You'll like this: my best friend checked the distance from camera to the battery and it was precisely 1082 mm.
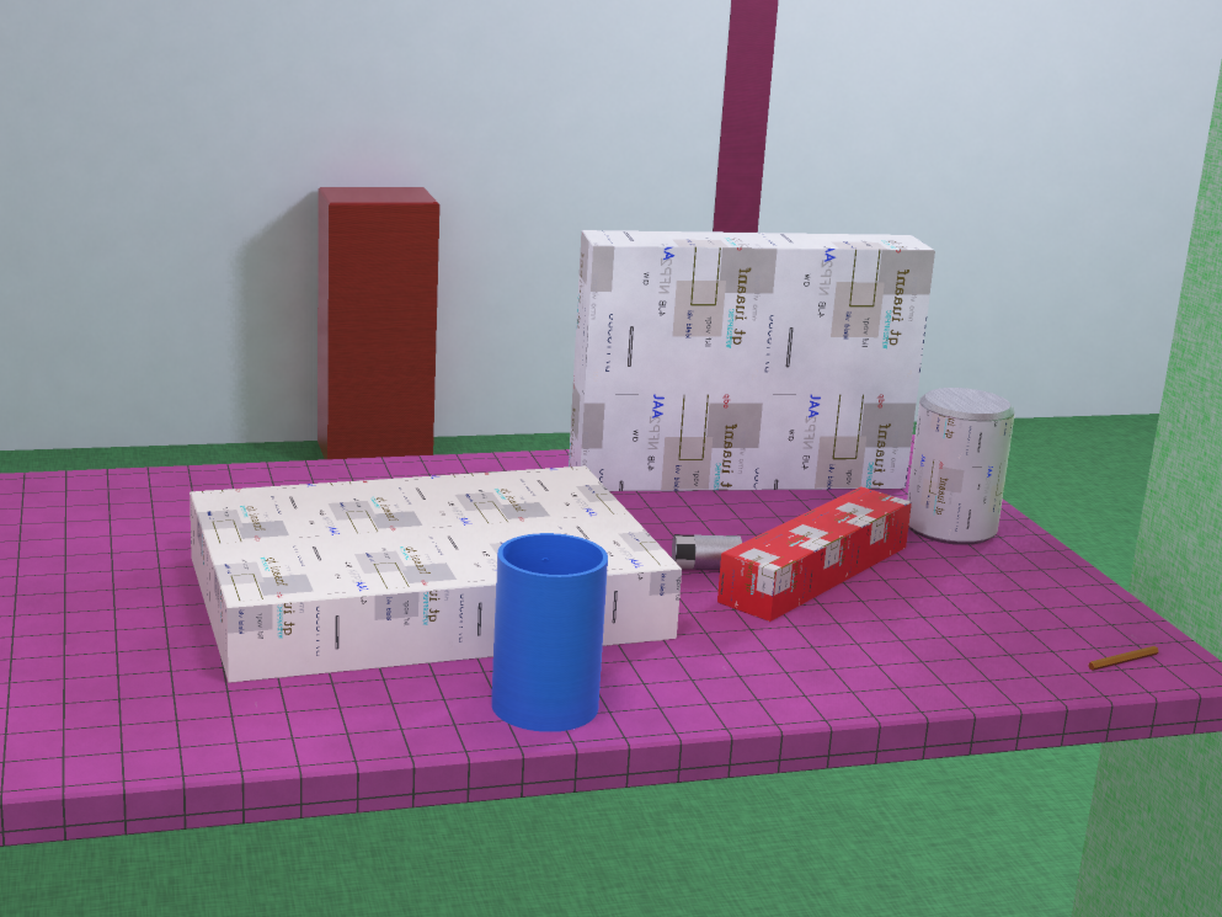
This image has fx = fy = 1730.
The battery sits 1082 mm from the camera.
